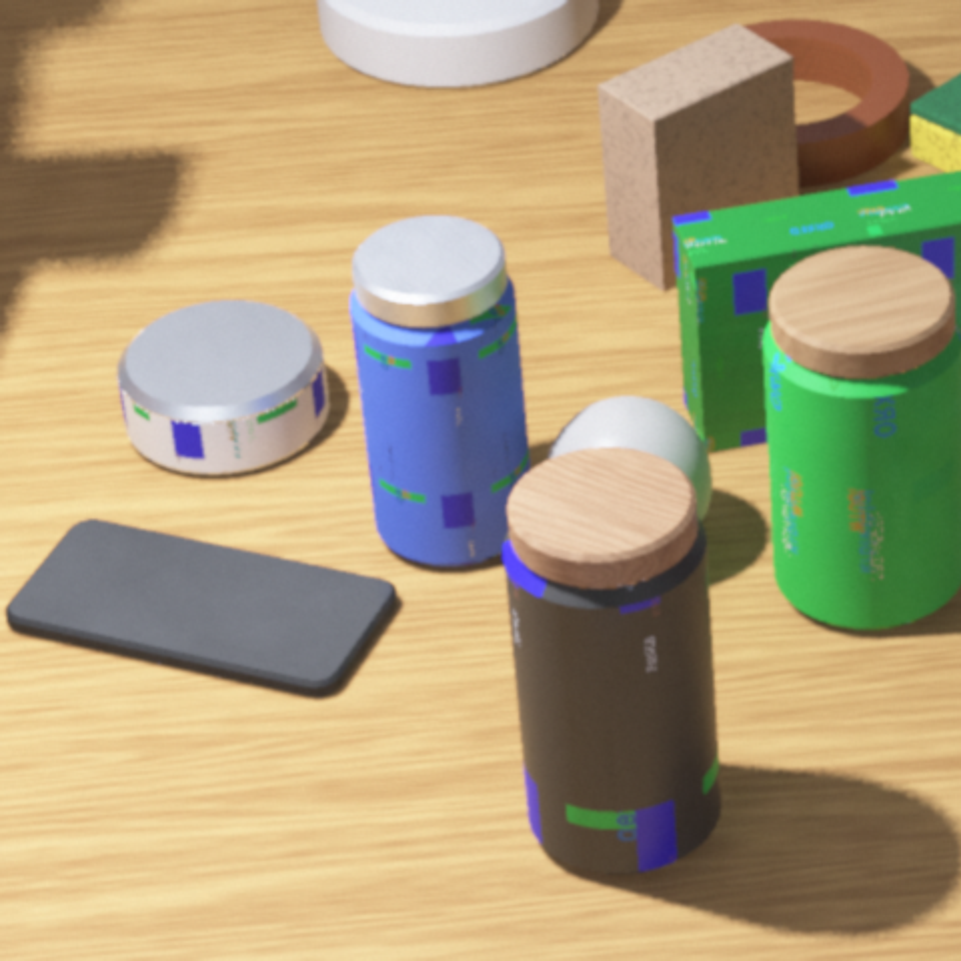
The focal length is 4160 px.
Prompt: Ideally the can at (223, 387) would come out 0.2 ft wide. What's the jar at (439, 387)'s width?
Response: I'd say 0.2 ft.

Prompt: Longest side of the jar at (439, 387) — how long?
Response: Somewhere around 0.5 ft.

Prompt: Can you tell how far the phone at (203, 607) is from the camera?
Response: 5.4 ft, roughly.

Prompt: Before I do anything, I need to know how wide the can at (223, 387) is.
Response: It measures about 0.3 ft.

